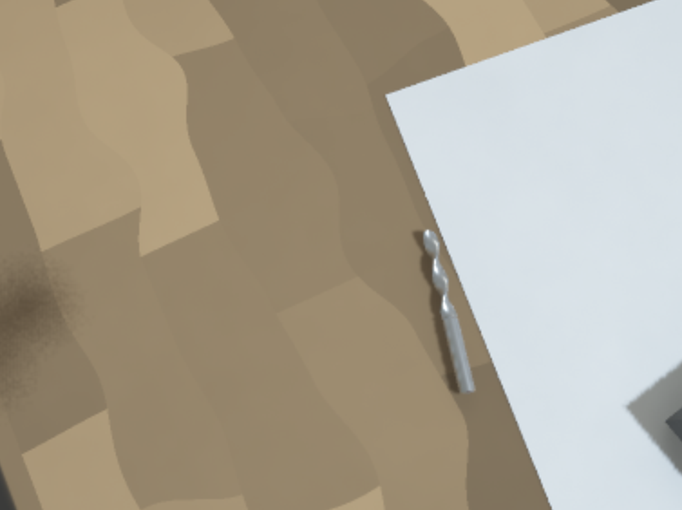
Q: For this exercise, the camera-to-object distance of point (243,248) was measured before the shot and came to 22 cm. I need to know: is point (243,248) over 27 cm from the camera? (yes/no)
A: No
